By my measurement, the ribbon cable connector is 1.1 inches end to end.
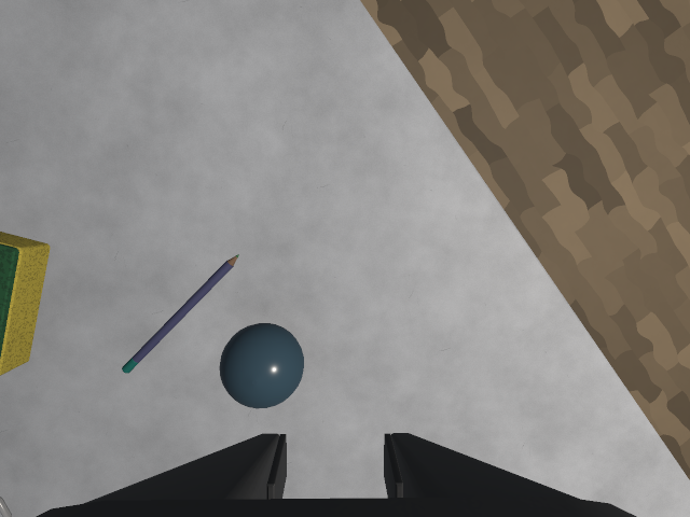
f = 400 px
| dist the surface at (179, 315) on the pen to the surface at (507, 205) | 40.5 inches |
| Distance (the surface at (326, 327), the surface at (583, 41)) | 47.1 inches |
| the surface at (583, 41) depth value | 43.2 inches |
